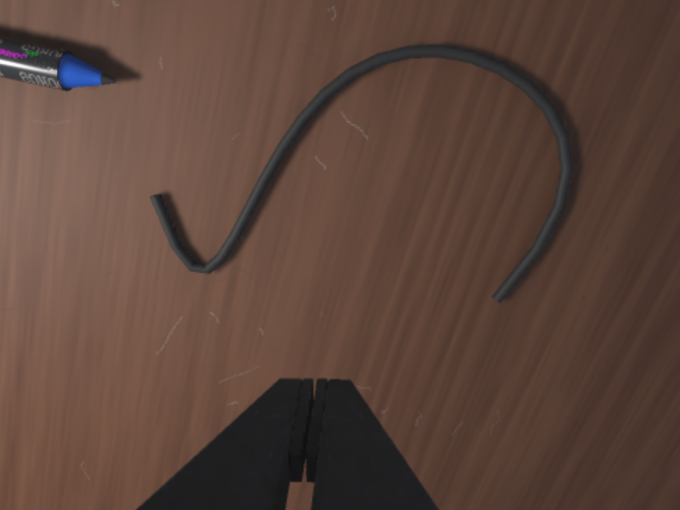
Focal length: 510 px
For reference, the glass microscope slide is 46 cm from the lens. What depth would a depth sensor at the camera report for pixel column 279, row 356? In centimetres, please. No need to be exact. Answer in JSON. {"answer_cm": 29}
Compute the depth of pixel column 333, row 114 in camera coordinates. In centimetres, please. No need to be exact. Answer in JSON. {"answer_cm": 24}
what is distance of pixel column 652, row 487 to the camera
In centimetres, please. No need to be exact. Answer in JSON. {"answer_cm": 31}
